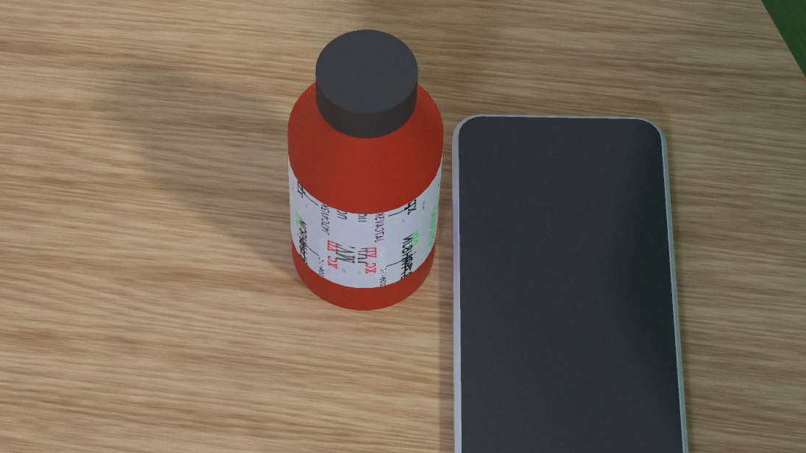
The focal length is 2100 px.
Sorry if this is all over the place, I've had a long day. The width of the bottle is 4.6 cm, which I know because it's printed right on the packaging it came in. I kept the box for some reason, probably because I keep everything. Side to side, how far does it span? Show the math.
Real size = 4.6 cm (as stated)
Answer: 4.6 cm
